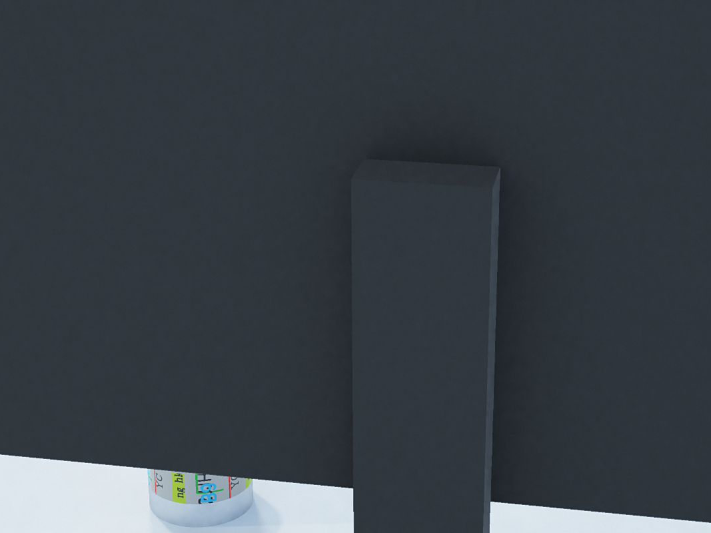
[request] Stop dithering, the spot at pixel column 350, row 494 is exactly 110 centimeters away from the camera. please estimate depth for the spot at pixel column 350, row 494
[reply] 110 centimeters.
